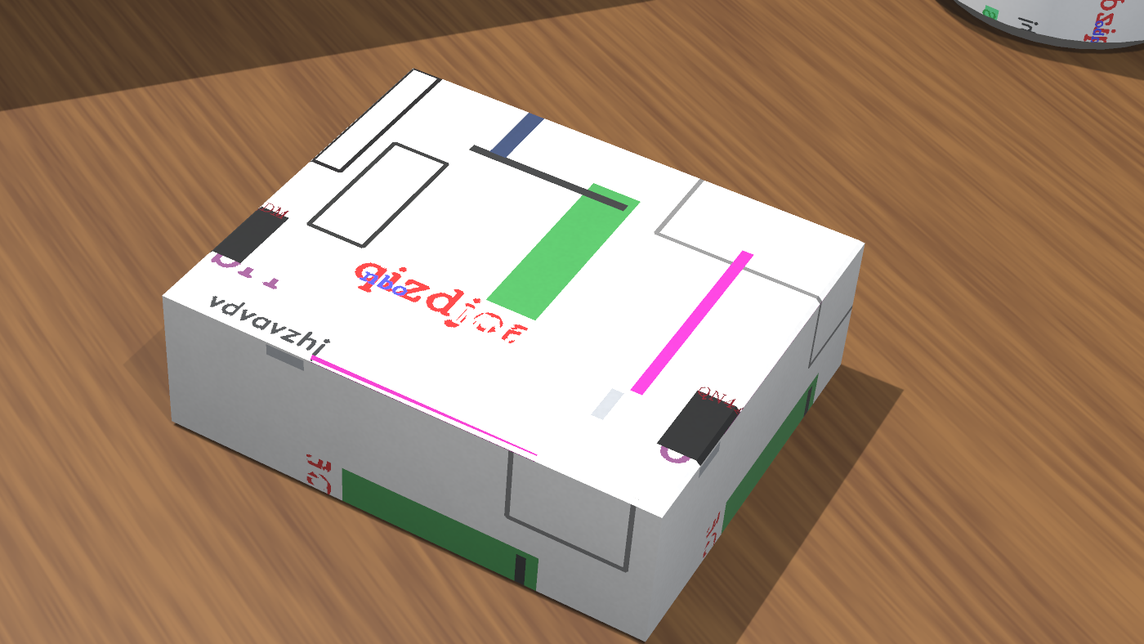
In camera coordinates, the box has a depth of 14.3 inches.
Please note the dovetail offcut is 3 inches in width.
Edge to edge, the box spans 3.9 inches.
